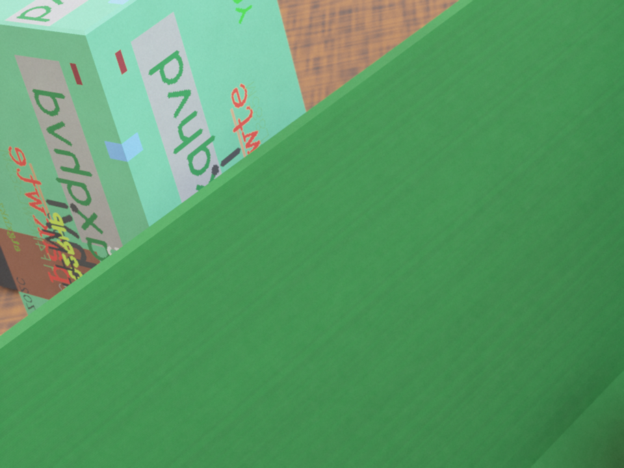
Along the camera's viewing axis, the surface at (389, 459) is 48 centimetres out.
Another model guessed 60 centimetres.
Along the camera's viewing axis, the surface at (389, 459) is 48 centimetres out.
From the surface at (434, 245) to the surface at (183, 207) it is 10 centimetres.
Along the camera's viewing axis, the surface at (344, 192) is 44 centimetres out.
